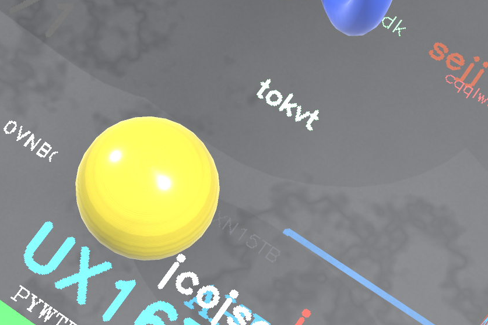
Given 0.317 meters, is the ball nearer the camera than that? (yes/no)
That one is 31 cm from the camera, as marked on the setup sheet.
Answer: yes
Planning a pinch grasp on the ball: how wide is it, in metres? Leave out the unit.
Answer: 0.036
